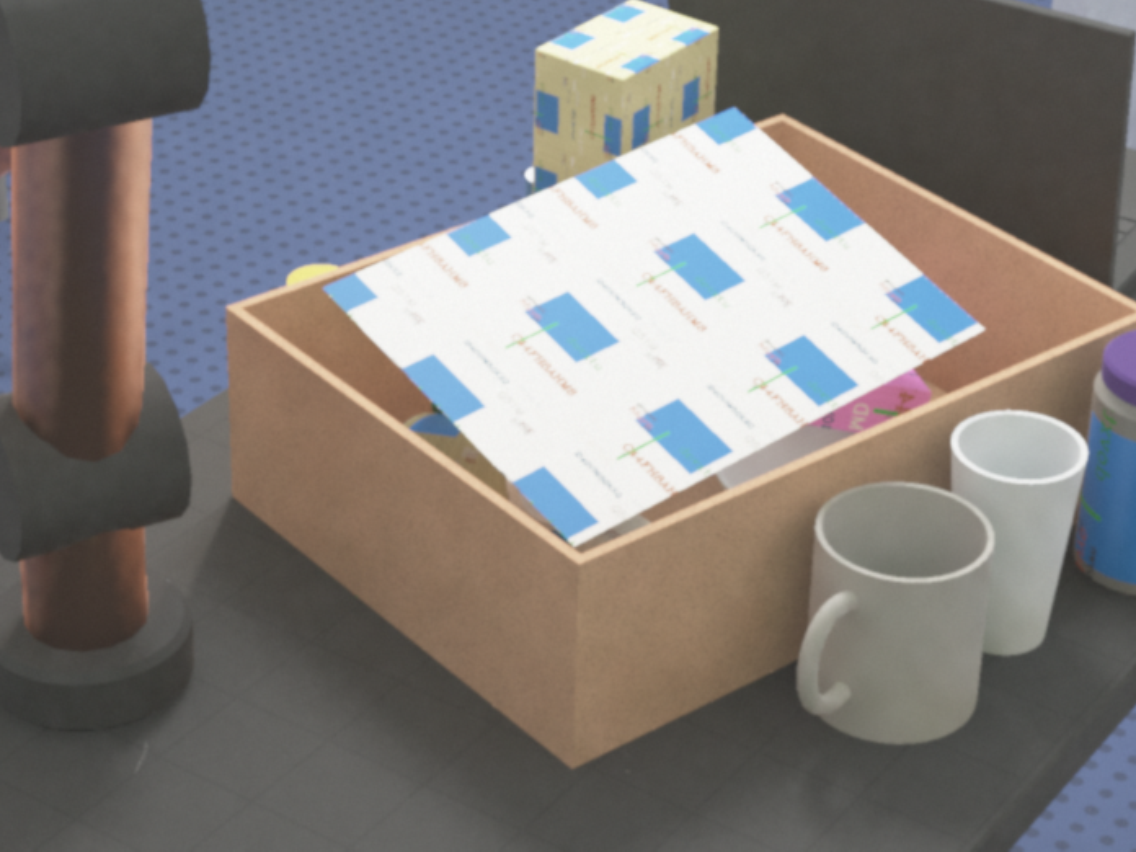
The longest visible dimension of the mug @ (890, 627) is 0.13 m.
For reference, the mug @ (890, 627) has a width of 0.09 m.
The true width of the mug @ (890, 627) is 0.09 m.
